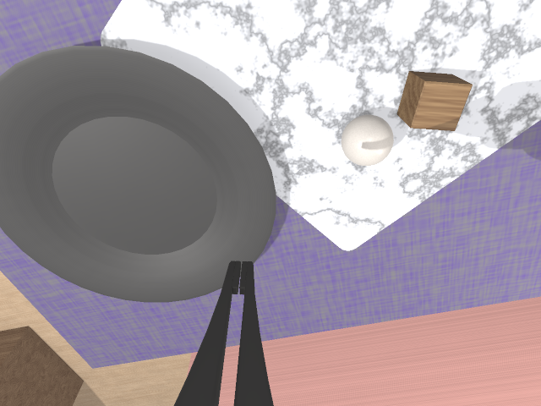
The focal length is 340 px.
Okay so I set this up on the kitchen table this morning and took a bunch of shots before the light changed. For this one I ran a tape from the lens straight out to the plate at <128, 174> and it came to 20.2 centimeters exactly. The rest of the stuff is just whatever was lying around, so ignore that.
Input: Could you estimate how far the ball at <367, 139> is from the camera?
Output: Approx. 16.7 centimeters.
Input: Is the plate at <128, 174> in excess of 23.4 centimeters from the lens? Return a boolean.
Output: False
